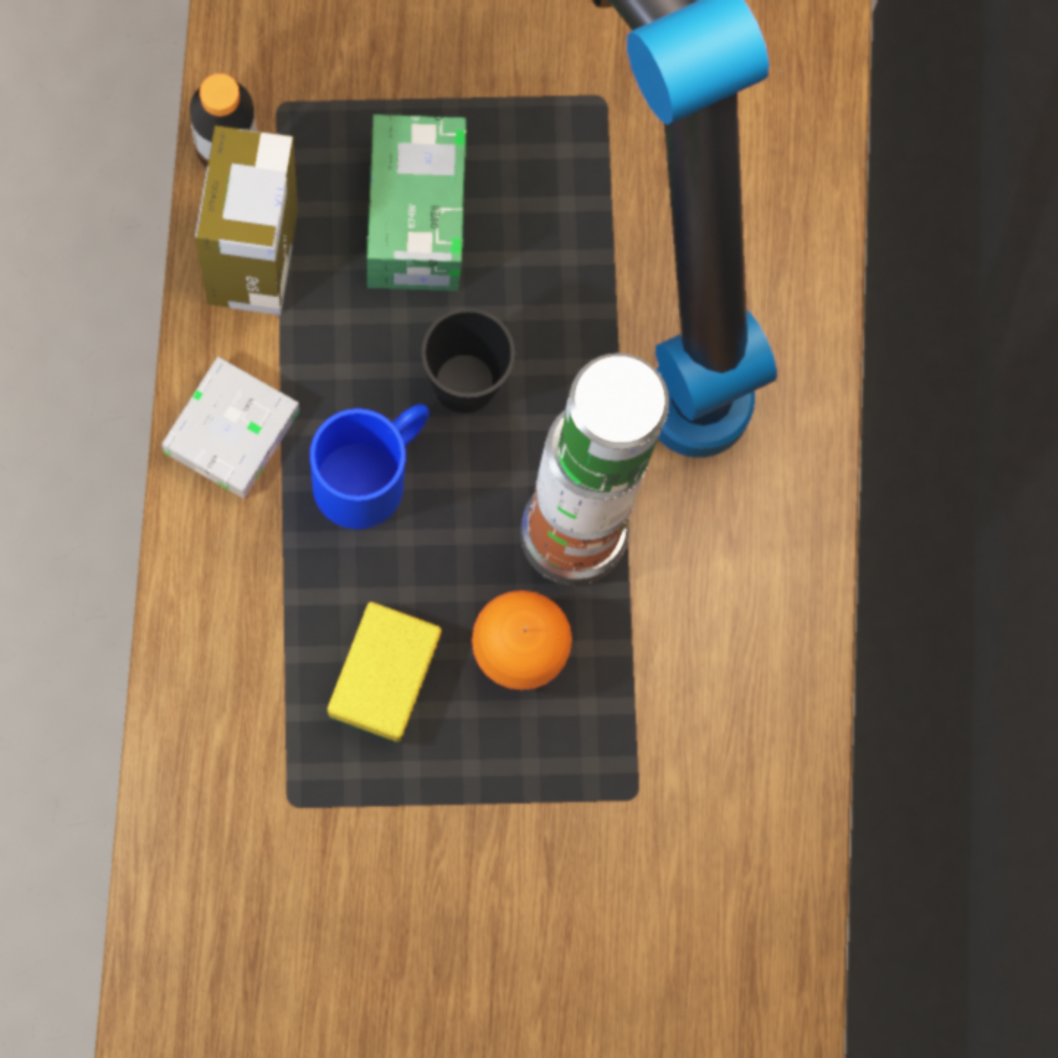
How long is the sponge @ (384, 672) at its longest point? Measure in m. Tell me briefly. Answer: 0.1 metres, roughly.
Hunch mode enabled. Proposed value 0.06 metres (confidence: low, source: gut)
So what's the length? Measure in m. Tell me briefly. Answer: Maybe 0.1 metres.
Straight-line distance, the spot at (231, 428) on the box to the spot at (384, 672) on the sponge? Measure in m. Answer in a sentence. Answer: I get 0.23 metres.
